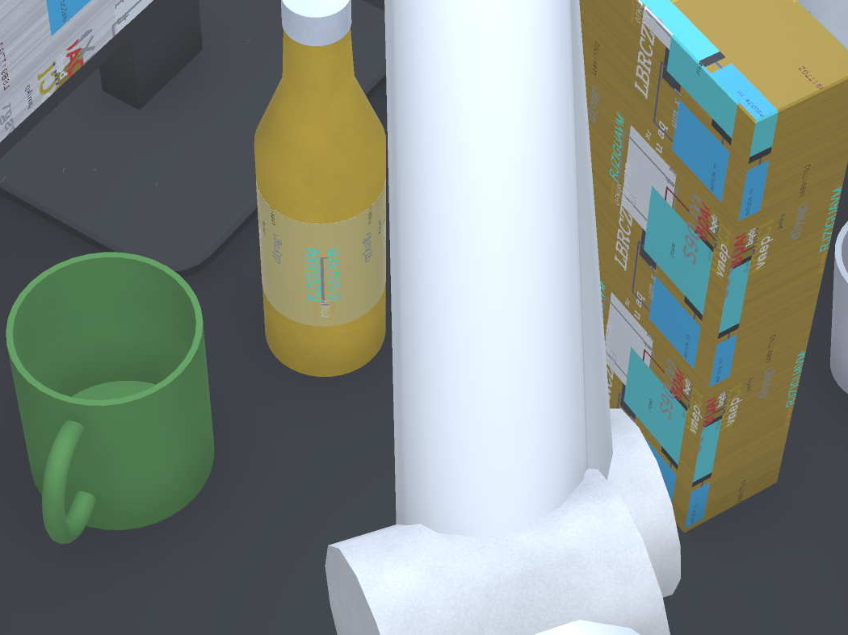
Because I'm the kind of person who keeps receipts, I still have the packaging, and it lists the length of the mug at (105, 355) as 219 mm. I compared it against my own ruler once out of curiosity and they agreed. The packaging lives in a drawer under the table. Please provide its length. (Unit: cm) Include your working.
Real size = 21.9 cm (from the question)
There's nothing to calculate: the length is 21.9 cm.
